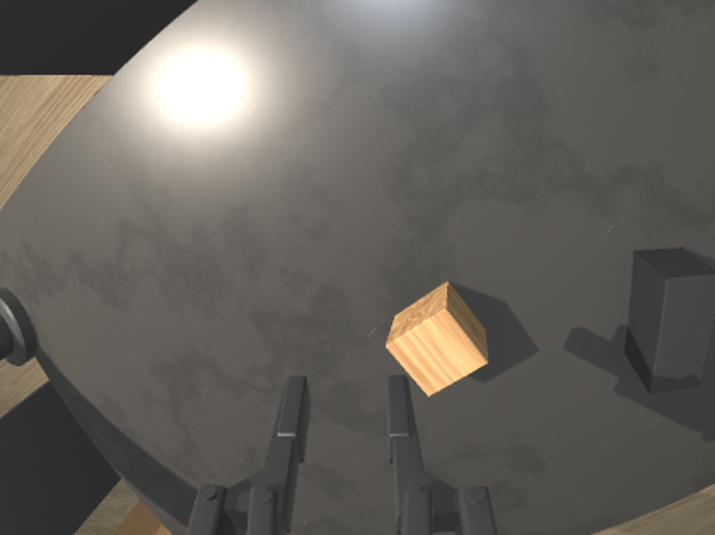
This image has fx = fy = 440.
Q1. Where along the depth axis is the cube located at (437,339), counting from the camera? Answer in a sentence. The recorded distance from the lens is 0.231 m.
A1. The range from the camera to the cube located at (437,339) is 0.231 m.

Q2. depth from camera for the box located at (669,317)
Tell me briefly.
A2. The depth at the box located at (669,317) is 0.188 m.

